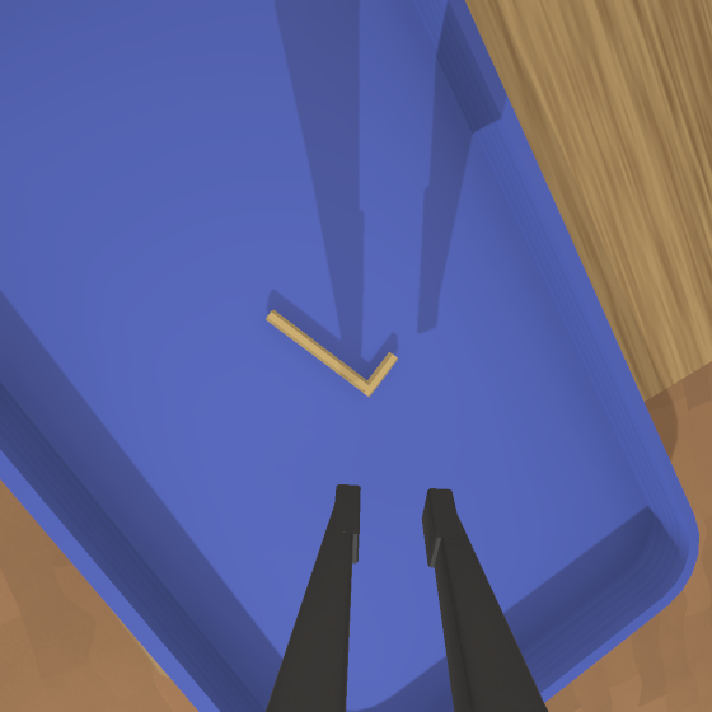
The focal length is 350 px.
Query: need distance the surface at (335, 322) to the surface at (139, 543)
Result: 0.098 m
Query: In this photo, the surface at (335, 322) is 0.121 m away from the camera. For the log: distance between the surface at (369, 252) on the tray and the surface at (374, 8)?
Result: 0.077 m
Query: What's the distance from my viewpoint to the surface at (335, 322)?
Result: 0.121 m
